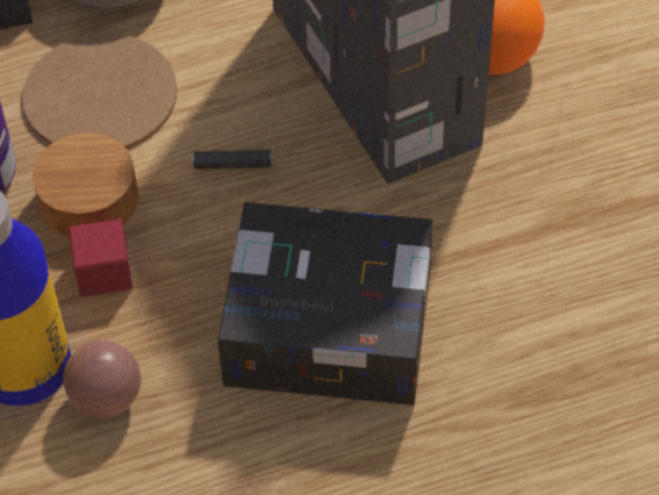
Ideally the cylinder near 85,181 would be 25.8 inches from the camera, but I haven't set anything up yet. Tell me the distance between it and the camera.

~37.9 inches

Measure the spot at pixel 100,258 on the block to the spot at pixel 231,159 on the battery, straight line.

~4.2 inches

